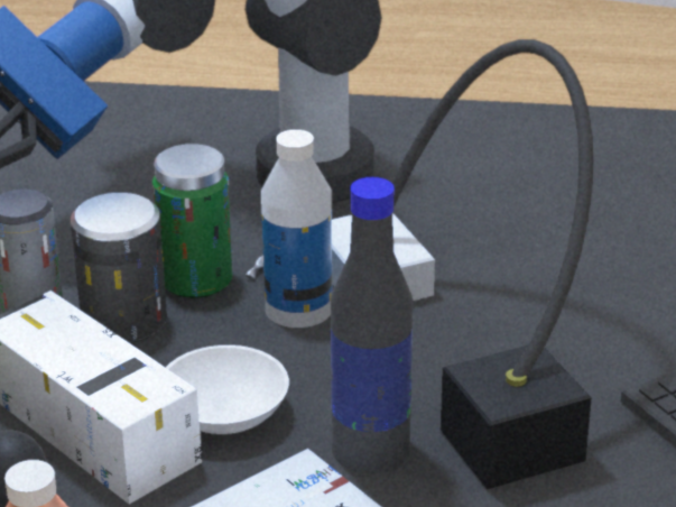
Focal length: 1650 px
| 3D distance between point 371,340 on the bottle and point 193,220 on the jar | 11 inches. |
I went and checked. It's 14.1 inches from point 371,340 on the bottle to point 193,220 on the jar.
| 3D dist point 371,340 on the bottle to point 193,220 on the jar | 14.1 inches. |
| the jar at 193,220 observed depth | 70.7 inches. |
